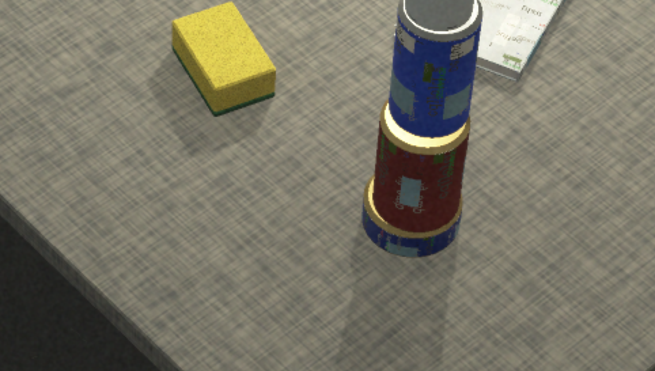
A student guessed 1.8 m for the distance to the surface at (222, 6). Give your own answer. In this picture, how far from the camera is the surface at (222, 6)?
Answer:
2.11 m.
